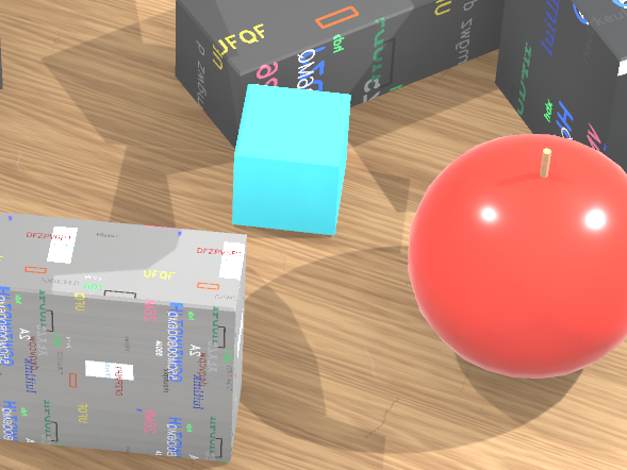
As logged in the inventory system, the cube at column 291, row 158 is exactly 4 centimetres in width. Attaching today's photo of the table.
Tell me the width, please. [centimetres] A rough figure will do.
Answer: 4 centimetres
